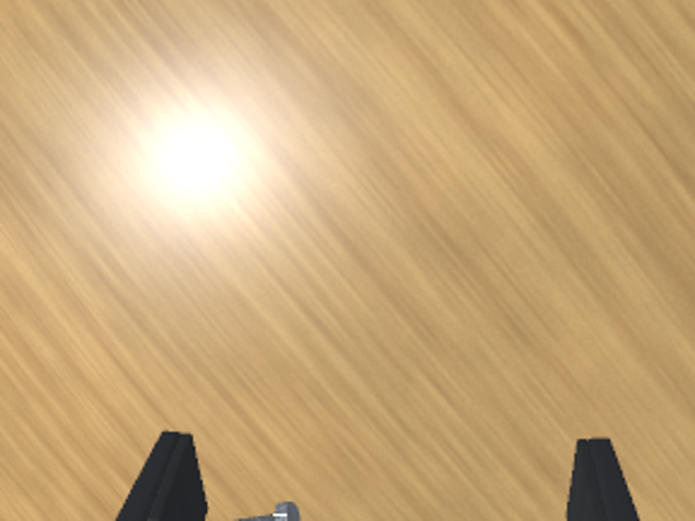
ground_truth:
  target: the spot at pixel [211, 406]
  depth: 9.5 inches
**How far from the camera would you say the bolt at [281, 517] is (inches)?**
Roughly 9.1 inches.

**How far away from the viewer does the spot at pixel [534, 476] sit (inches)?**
Roughly 8.6 inches.

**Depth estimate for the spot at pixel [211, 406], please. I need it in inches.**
9.5 inches.

